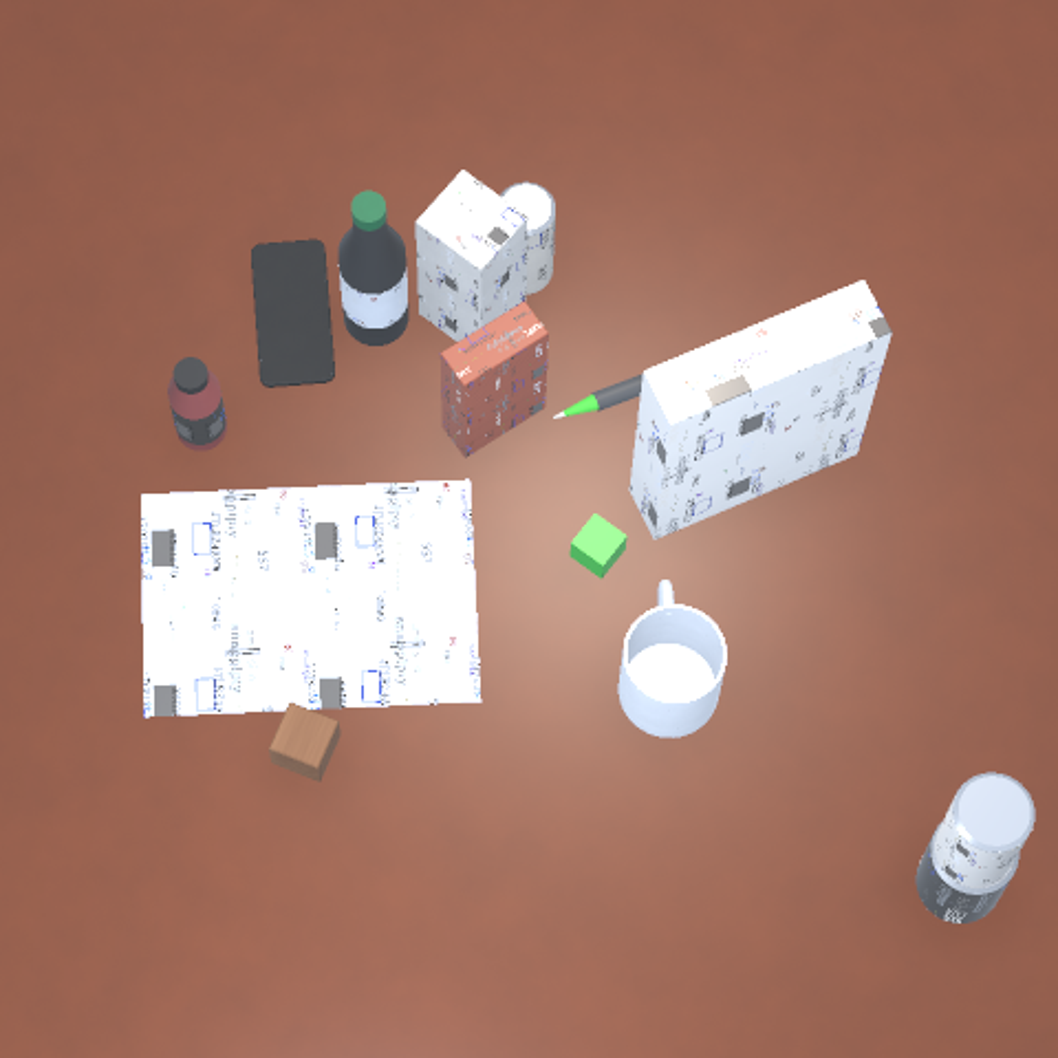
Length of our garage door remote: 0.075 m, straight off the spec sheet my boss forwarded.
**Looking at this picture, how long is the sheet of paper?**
0.29 m

